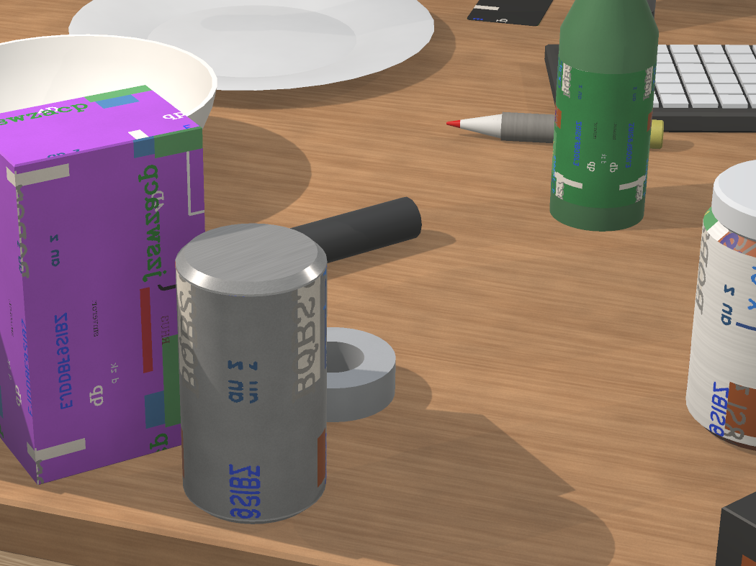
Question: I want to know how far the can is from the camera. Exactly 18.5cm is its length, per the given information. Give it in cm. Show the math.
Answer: Physical size = 18.5 cm (given)
Opposite edges: (251, 224), (251, 523)
Size in the image = 523 - 224 = 299 px
Focal length: about 2000 px
Distance from the camera = focal length * physical size / size in the image = 2000 * 18.5 / 299 = 123.7 cm
